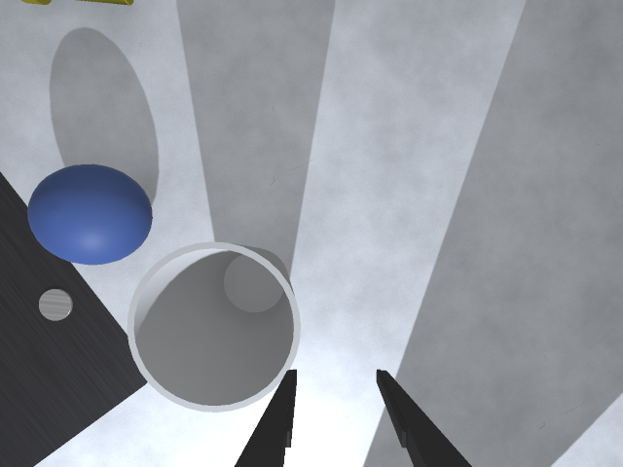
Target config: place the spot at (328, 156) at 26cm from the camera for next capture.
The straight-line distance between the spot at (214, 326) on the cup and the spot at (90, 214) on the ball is 10cm.
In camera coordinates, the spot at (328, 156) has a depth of 23cm.
